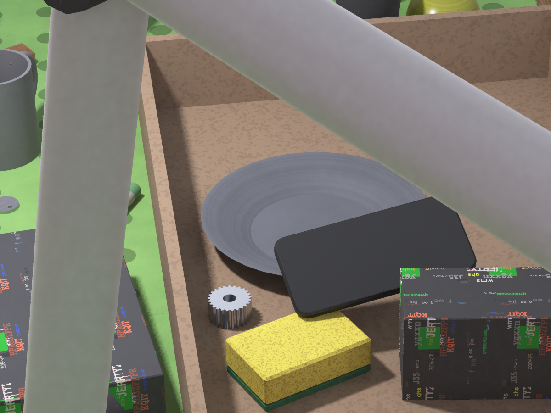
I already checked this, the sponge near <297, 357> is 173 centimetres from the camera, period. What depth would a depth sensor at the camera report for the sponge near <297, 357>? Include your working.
Depth = 173.0 cm (from the question)
So the depth is 173.0 cm.
